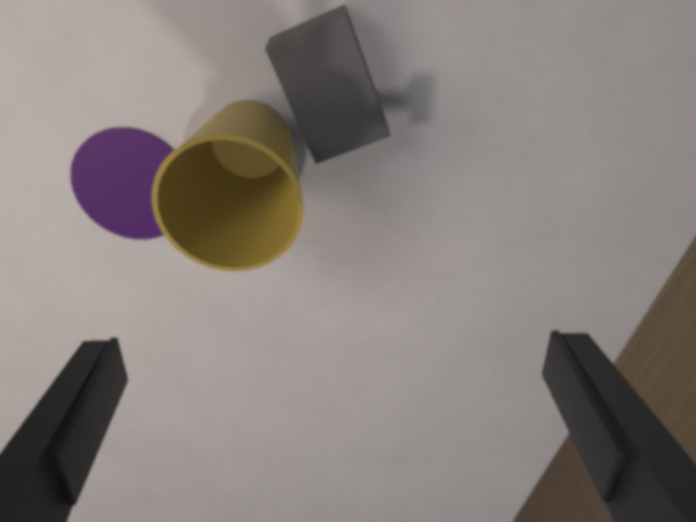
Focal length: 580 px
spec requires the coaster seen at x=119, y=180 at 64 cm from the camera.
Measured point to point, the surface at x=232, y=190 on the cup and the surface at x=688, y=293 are 155.7 cm apart.
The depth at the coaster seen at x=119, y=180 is 43.9 cm.
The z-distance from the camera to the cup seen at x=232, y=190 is 42.2 cm.
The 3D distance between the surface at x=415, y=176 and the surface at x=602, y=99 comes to 13.9 cm.
